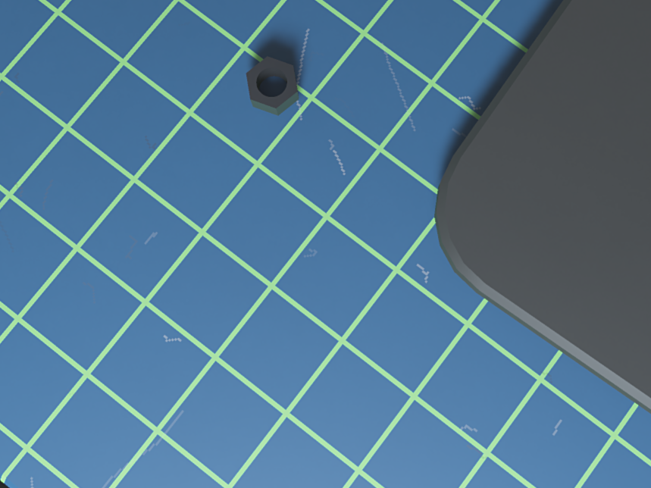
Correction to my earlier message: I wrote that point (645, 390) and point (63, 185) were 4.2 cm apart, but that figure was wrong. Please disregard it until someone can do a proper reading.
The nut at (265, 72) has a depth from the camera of 23.7 cm.
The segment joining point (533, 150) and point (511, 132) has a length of 0.7 cm.
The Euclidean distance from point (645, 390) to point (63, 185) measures 16.1 cm.
